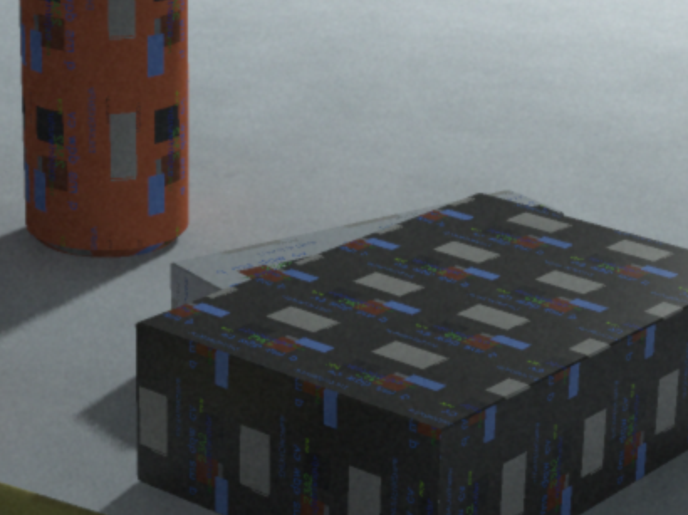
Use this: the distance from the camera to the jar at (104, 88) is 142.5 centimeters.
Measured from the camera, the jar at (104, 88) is 142.5 centimeters away.
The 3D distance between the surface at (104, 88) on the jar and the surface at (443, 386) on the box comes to 46.1 centimeters.
